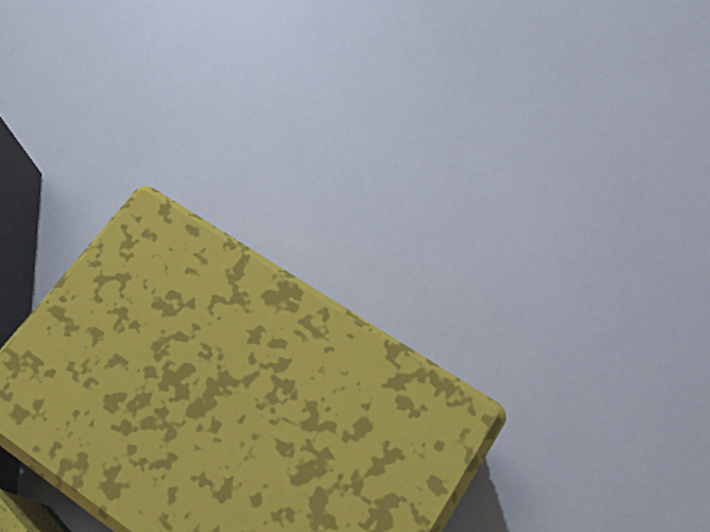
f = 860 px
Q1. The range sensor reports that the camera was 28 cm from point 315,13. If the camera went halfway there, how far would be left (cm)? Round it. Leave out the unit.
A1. 14

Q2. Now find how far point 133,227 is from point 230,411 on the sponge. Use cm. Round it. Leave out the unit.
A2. 5

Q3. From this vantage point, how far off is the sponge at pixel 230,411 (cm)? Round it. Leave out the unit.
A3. 19

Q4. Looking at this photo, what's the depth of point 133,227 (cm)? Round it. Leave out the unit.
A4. 20

